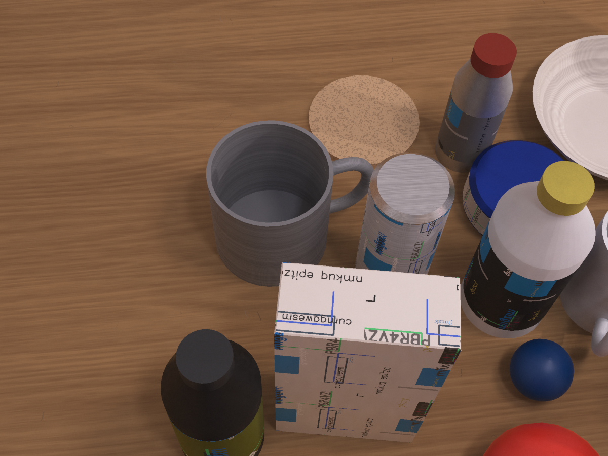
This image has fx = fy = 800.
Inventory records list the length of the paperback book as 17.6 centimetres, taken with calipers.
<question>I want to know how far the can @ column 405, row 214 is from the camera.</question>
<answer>About 48.6 centimetres.</answer>
